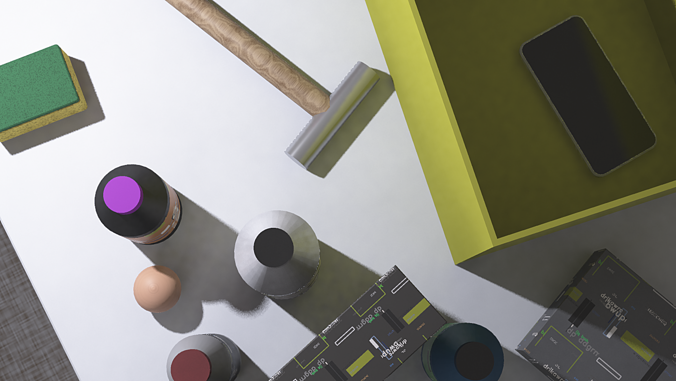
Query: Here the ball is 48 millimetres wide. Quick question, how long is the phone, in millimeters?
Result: 167 millimetres.
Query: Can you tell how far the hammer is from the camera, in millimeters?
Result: 1073 millimetres.
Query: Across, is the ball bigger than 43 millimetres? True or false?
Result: True.
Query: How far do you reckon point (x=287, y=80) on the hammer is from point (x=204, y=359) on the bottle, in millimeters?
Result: 331 millimetres.
